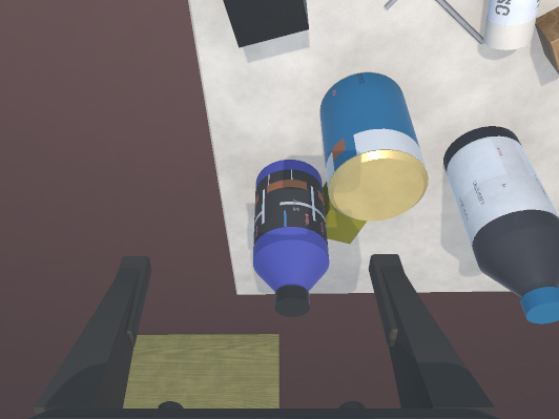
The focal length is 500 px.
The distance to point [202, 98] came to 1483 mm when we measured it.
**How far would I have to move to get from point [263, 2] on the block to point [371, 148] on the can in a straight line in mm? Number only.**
125

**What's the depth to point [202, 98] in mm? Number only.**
1483

